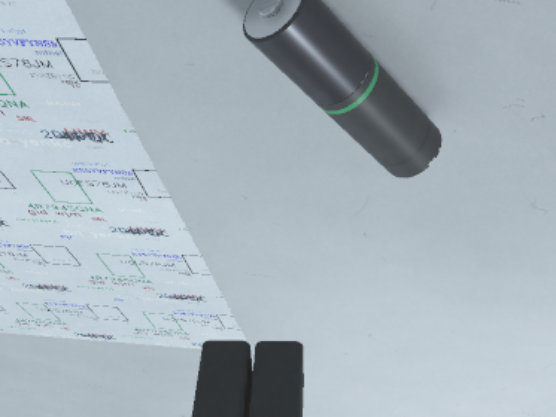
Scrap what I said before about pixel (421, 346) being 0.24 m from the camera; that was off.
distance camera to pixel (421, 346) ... 0.308 m.
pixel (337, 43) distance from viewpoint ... 0.147 m.
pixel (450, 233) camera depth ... 0.224 m.
